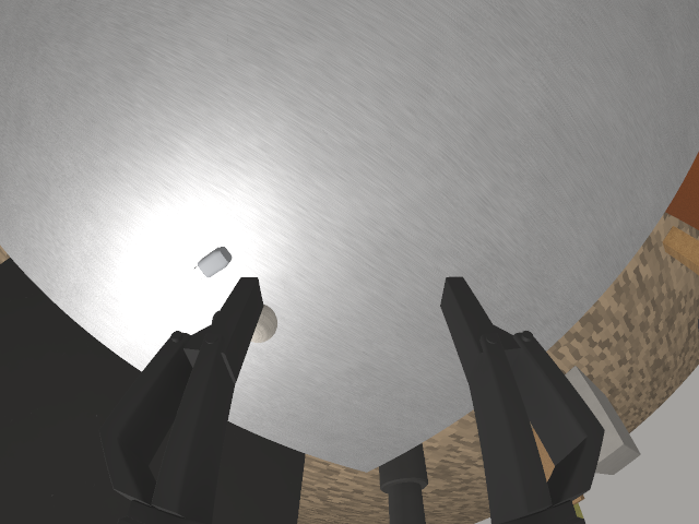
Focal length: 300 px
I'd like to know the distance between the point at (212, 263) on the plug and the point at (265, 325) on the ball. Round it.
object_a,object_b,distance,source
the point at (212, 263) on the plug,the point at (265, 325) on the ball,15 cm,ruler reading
It's 15 cm.
